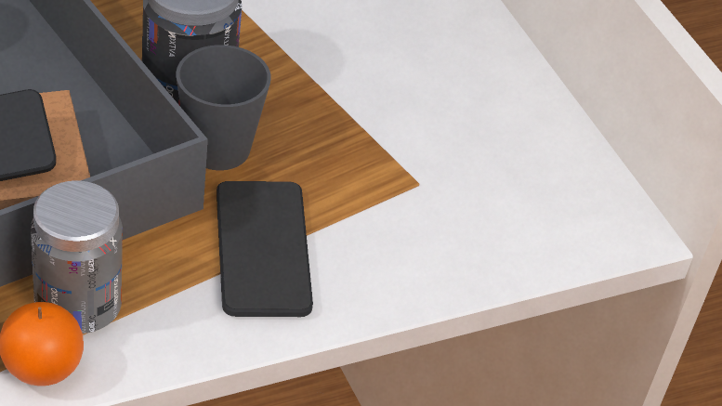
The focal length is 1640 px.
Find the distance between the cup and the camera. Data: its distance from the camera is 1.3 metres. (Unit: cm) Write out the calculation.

Distance from the camera = 130.0 cm (your figure)
No estimate is needed, so the answer is 130.0 cm.
